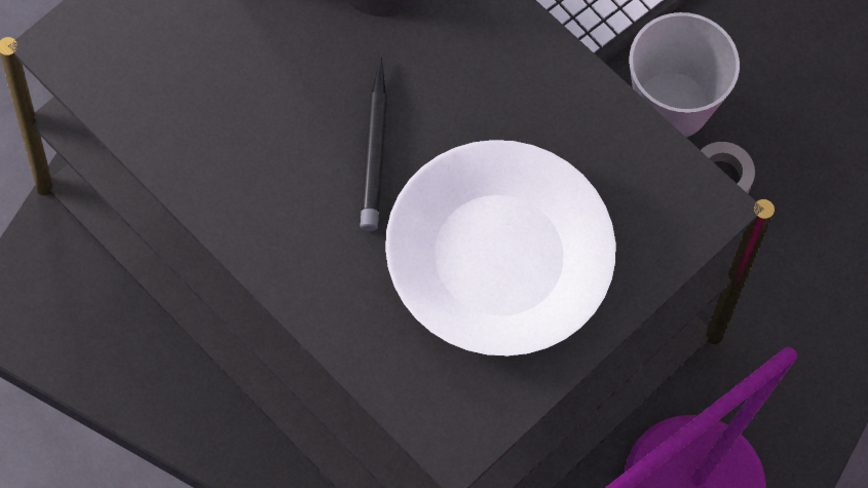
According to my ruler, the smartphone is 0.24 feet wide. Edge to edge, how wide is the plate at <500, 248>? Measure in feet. 0.5
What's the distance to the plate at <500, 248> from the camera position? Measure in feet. 6.4
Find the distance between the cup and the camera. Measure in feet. 7.6
